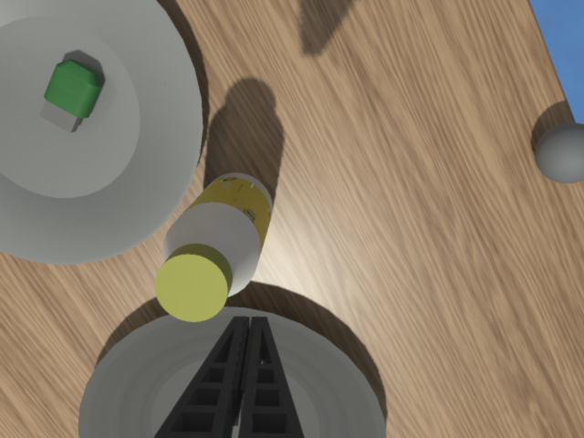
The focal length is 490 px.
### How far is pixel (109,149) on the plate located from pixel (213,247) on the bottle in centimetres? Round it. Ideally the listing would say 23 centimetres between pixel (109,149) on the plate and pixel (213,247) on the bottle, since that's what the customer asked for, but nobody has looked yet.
14 centimetres

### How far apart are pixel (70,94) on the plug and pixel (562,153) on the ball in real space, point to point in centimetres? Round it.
28 centimetres

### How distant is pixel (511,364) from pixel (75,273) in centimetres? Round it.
31 centimetres

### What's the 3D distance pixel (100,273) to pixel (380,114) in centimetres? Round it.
21 centimetres

